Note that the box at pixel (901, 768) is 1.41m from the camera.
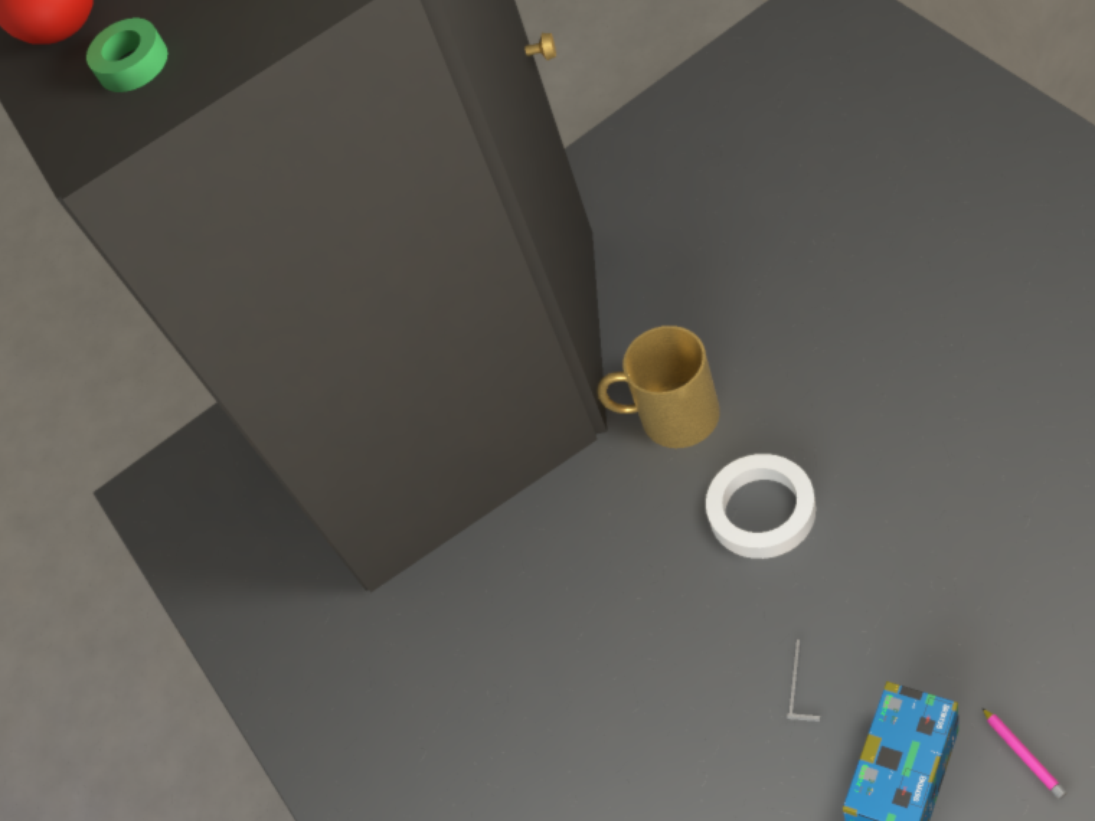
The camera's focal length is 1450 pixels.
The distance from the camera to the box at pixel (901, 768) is 1.41m.
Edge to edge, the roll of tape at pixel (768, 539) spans 0.12m.
